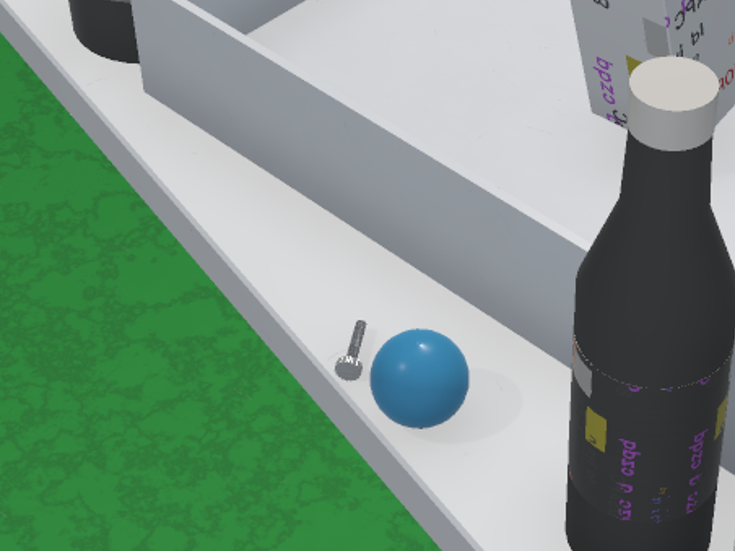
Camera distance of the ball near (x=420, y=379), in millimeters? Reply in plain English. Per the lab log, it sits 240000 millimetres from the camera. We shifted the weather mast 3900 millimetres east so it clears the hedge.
I think there's been a mix-up: it looks like 824 millimetres, not 240000 millimetres.
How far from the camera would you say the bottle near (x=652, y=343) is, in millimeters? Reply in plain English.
692 millimetres or so.
